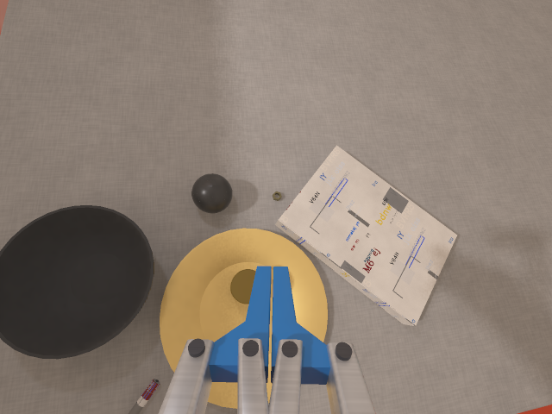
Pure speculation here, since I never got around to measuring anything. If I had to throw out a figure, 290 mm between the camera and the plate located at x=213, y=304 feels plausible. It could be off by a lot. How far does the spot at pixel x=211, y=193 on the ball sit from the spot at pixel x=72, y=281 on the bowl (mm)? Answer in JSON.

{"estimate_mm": 207}

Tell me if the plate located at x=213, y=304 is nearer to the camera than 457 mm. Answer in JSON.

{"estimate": true}

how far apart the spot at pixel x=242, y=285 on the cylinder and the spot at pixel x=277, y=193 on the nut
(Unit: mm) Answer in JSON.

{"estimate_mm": 160}

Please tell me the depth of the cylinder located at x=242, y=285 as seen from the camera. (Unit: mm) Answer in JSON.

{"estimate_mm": 320}

